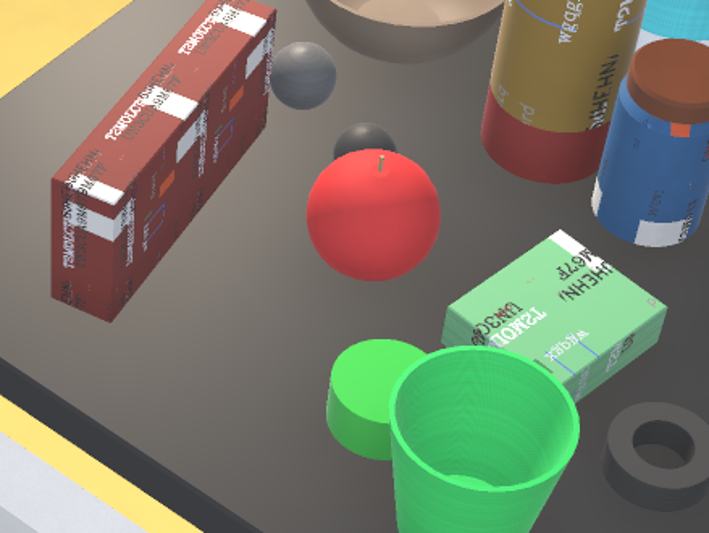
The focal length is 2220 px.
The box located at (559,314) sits 1.181 meters from the camera.
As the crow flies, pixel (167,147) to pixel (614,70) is 0.259 meters.
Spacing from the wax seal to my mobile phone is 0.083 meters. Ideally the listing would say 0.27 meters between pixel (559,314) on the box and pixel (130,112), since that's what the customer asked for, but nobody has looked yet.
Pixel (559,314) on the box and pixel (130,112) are 0.25 meters apart.
